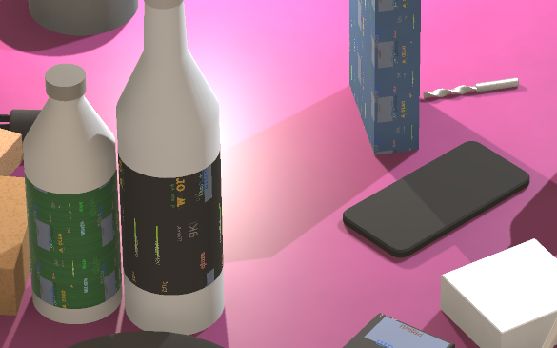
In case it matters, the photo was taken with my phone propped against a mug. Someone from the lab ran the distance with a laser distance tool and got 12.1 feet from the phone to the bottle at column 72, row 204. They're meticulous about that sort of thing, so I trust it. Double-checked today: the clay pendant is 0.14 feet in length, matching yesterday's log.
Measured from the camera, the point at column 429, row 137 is 13.2 feet away.
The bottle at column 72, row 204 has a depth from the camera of 12.1 feet.
